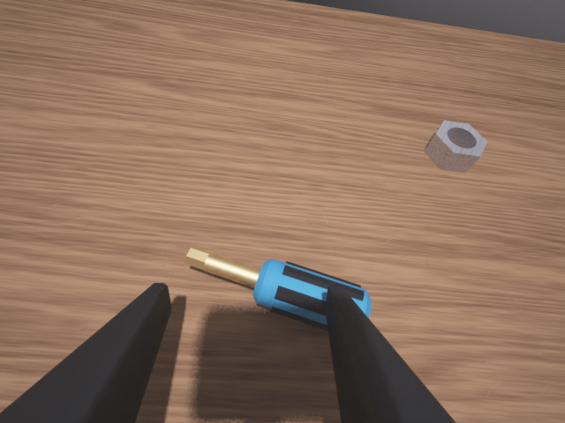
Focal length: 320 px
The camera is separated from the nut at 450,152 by 214 mm.
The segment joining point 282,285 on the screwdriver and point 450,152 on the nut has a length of 151 mm.
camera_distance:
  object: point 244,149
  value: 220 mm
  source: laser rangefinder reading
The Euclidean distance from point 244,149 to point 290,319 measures 117 mm.
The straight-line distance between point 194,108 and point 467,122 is 219 mm.
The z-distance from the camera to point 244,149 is 220 mm.
